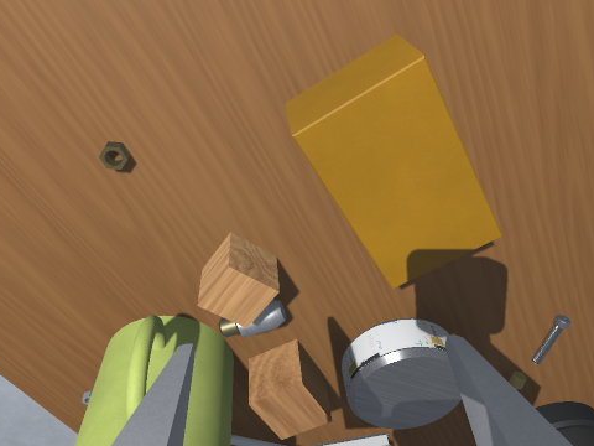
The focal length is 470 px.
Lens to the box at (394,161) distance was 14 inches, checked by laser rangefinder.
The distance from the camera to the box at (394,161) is 14 inches.
